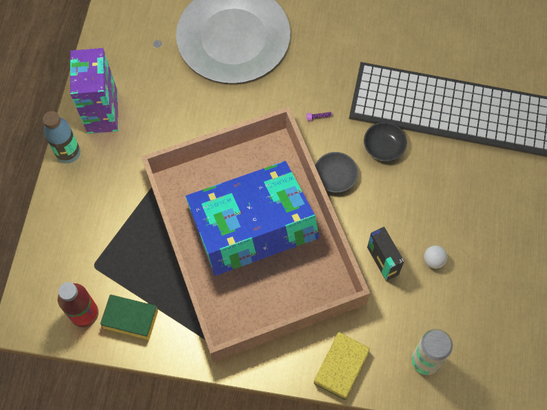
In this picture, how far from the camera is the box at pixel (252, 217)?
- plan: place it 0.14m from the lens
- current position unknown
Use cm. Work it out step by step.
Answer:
Real size ≈ 20.4 cm
Opposite edges: (199, 236), (305, 197)
Size in the image = √((305 − 199)² + (236 − 197)²) = 113 px
Focal length ≈ 920 px
Depth = focal length × real size / size in the image = 920 × 20.4 / 113 = 166.1 cm
